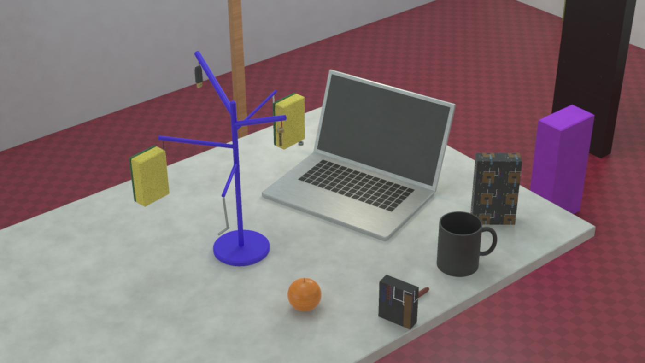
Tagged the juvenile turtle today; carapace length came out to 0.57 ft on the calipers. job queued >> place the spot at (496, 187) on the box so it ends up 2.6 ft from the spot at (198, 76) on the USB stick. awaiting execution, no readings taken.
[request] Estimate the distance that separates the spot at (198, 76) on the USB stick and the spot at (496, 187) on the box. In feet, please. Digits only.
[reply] 2.3
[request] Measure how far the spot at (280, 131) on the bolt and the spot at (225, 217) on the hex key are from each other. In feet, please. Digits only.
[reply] 0.7
